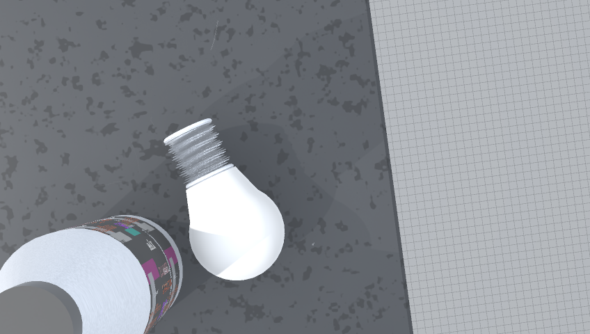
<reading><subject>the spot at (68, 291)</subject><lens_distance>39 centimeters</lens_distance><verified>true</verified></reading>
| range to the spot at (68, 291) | 39 centimeters |
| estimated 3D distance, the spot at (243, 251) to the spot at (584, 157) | 110.3 centimeters |
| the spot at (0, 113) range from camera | 58.2 centimeters |
